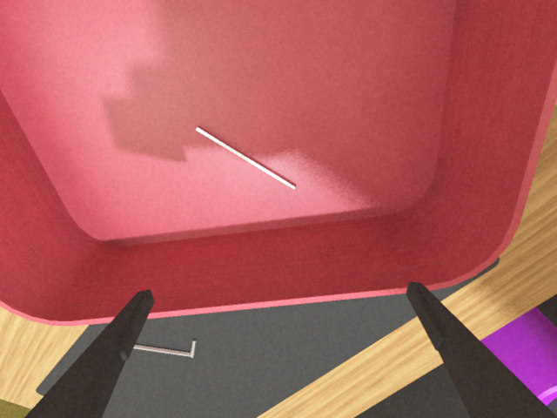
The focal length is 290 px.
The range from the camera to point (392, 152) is 20.8 centimetres.
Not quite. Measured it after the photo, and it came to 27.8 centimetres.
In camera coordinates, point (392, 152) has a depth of 27.8 centimetres.
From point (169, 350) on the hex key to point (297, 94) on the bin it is 38.6 centimetres.
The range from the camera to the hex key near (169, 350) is 41.9 centimetres.
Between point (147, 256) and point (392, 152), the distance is 26.8 centimetres.
